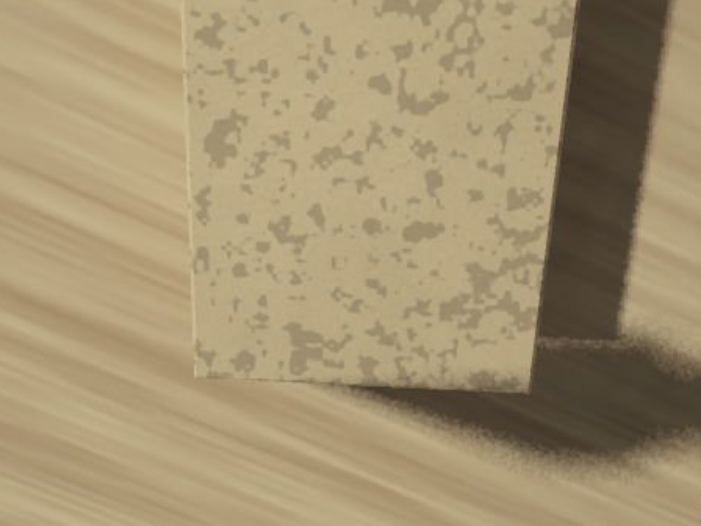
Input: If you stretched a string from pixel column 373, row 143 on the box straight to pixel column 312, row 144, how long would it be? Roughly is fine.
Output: About 1 cm.
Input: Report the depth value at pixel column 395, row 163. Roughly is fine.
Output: About 11 cm.
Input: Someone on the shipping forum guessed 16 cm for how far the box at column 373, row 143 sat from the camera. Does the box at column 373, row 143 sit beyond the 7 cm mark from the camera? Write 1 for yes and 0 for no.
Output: 1
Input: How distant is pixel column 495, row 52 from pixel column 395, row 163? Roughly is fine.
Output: About 2 cm.
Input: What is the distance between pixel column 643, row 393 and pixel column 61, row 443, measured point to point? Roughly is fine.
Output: About 13 cm.
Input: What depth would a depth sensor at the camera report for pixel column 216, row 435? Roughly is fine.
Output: About 16 cm.
